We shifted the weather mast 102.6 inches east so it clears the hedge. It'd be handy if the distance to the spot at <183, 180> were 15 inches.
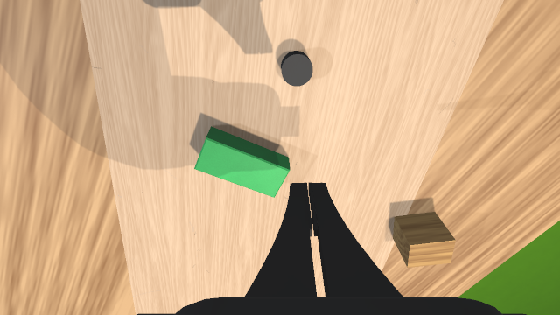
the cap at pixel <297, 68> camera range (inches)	7.3
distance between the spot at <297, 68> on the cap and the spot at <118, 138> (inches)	5.6
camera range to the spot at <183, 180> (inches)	9.4
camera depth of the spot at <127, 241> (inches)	10.7
